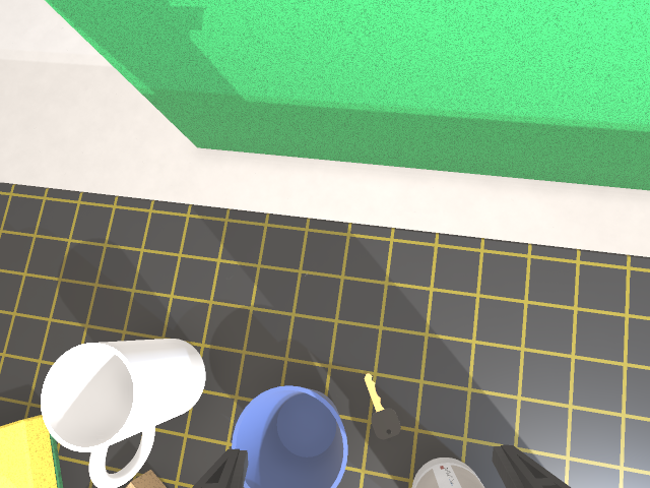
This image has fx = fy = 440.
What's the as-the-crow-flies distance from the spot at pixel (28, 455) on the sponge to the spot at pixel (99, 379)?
Looks like 0.1 m.
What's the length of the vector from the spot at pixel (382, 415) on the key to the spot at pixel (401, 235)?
approx 0.156 m
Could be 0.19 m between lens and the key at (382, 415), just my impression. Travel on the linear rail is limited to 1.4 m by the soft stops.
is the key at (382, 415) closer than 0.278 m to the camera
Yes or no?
no
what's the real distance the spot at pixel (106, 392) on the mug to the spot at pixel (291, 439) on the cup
They're about 0.158 m apart.
